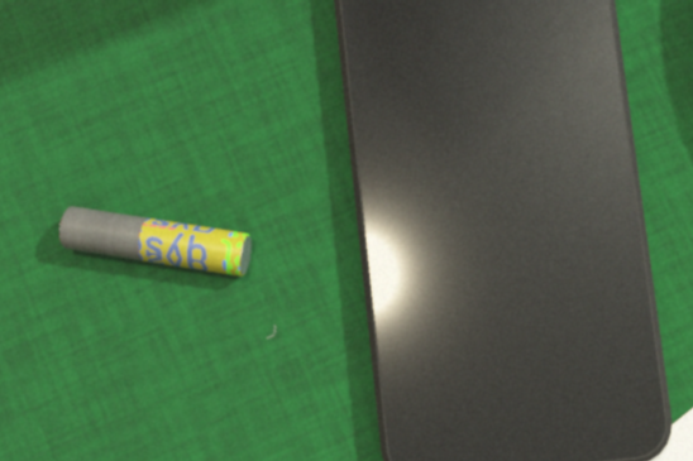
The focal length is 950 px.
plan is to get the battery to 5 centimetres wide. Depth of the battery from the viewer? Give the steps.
Real size ≈ 1.0 cm
Edges: (151, 262), (158, 220)
Size in the image = √((158 - 151)² + (262 - 220)²) = 43 px
Depth = focal length × real size / size in the image = 950 × 1.0 / 43 = 22.1 cm
